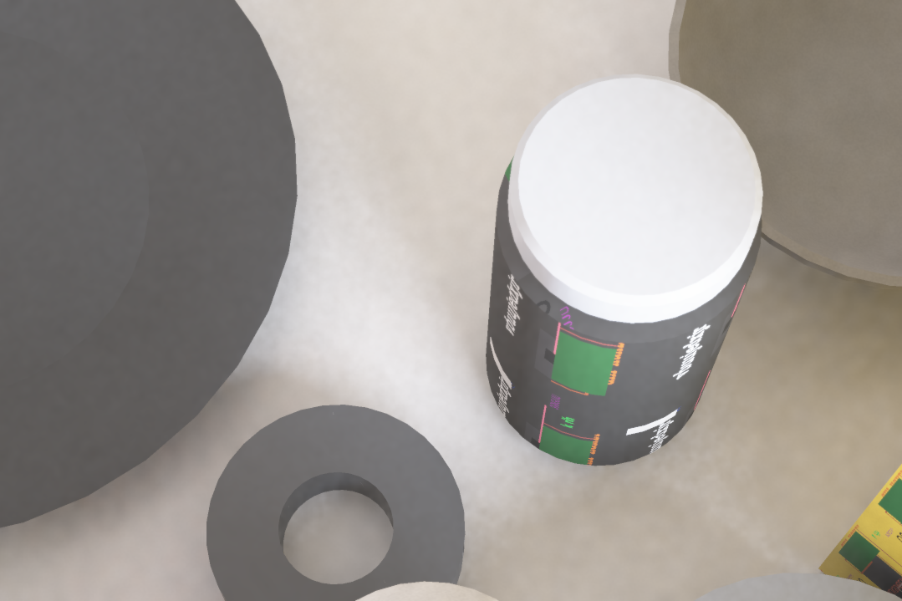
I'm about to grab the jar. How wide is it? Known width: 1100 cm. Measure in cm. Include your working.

1100 cm can't be right, so I'll go by the picture.
Distance from the camera ≈ 48.7 cm
Edge pixels: (492, 260), (748, 279)
Span in pixels = √((748 − 492)² + (279 − 260)²) = 257 px
Focal length ≈ 1990 px
Actual span = distance from the camera × span in pixels ÷ focal length = 48.7 × 257 ÷ 1990 = 6.3 cm
